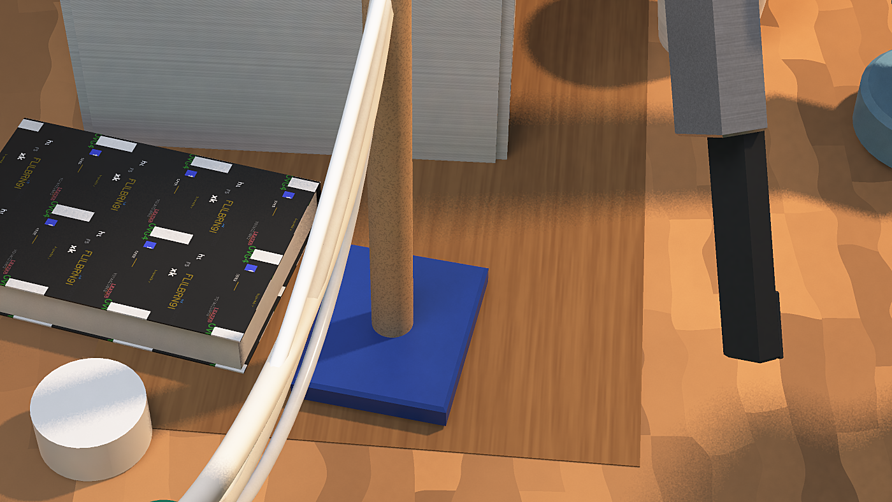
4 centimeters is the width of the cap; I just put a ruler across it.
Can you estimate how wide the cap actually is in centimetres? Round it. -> 4 centimeters.
